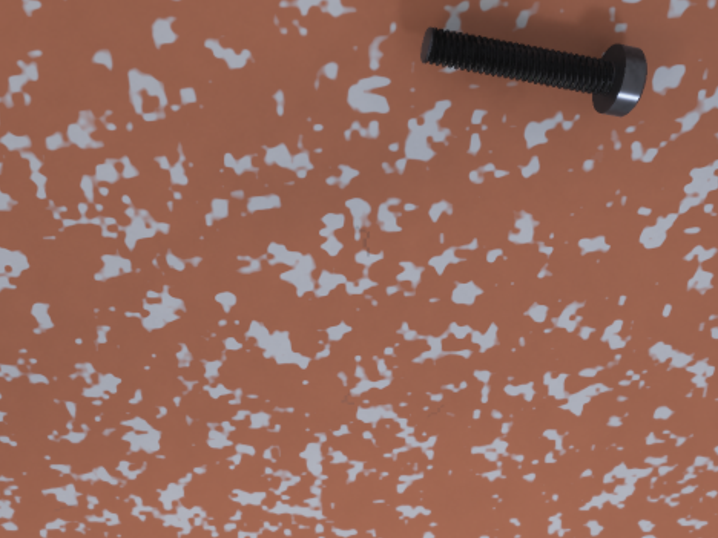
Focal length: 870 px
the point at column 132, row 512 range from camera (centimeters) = 20.4
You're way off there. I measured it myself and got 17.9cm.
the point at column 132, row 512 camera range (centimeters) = 17.9
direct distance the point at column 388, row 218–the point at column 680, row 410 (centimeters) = 7.4
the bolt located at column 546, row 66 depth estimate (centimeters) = 12.2
